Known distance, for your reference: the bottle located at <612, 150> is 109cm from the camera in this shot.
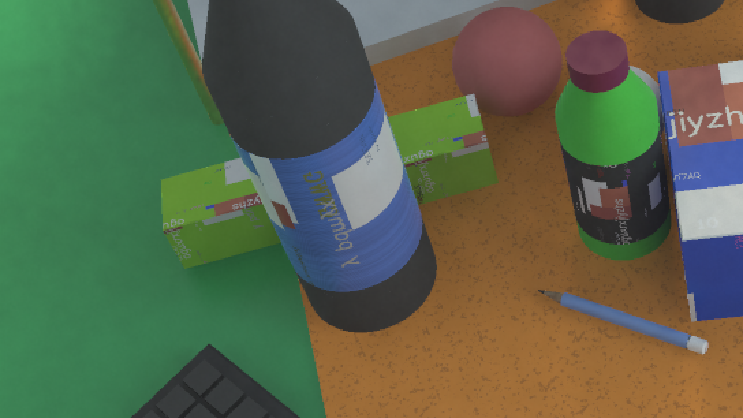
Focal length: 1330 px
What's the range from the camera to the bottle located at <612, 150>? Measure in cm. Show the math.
Distance ≈ 109.0 cm (given)
No estimate is needed, so the answer is 109.0 cm.
